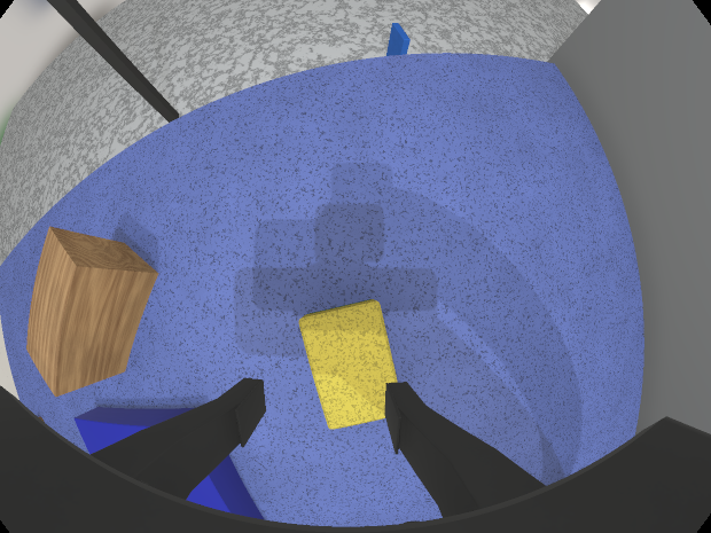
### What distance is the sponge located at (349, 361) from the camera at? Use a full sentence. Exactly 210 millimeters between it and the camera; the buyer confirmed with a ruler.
Relative to the camera, the sponge located at (349, 361) sits at a depth of 210 millimeters.

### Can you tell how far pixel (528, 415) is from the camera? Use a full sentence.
Measured from the camera, pixel (528, 415) is 249 millimeters away.

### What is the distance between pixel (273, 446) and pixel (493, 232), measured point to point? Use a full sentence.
From pixel (273, 446) to pixel (493, 232) it is 332 millimeters.

